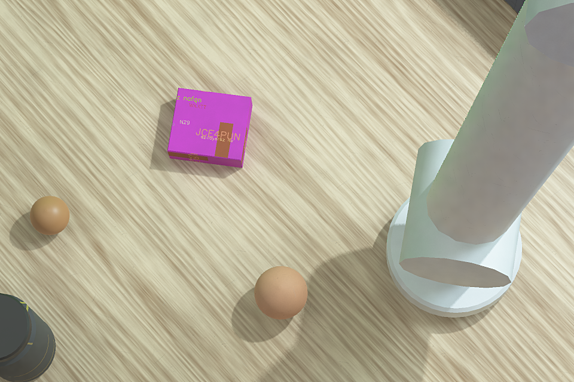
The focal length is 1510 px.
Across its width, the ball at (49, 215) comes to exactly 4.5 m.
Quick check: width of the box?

about 0.08 m

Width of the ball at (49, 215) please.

4.5 m can't be right. It looks like about 0.04 m.

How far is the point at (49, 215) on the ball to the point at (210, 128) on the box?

about 0.2 m

